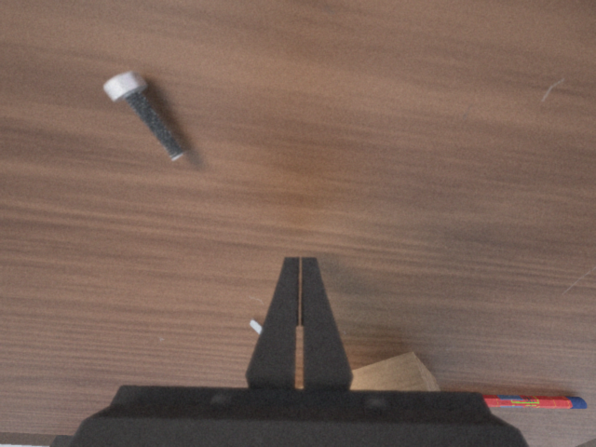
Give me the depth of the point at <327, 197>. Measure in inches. approx. 4.1 inches
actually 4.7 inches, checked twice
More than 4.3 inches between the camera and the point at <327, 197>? yes
